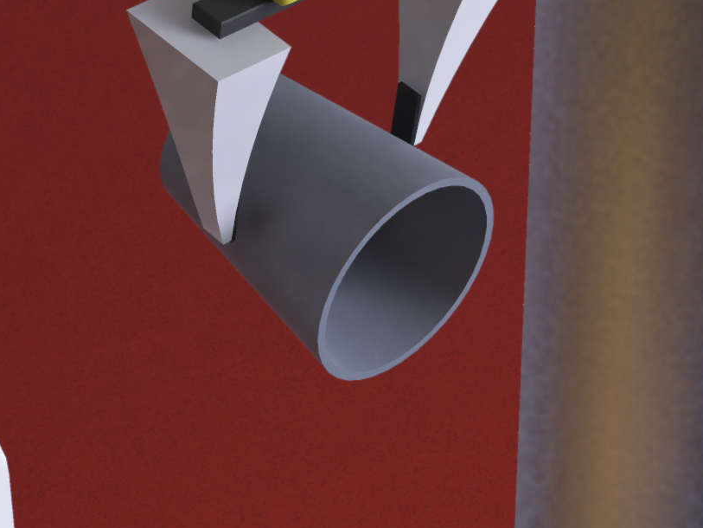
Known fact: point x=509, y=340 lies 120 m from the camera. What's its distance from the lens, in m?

I think there's been a mix-up: it looks like 2.694 m, not 120 m.

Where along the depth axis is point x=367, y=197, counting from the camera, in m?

approx. 0.852 m

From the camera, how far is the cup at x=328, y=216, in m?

approx. 0.854 m

